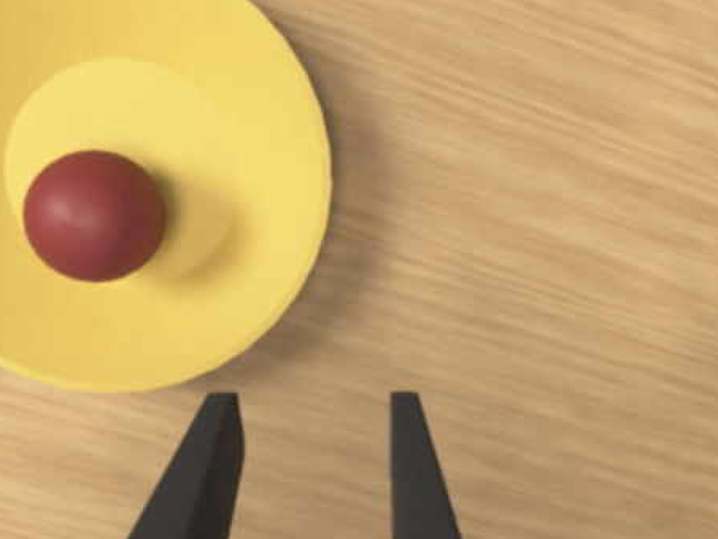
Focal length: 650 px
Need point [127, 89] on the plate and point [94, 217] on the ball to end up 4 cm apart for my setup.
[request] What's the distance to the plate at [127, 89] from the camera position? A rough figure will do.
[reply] 22 cm.
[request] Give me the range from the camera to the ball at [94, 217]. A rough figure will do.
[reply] 19 cm.
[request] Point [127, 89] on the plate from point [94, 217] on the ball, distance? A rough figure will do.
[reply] 6 cm.
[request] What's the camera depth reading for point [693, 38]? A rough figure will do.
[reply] 24 cm.
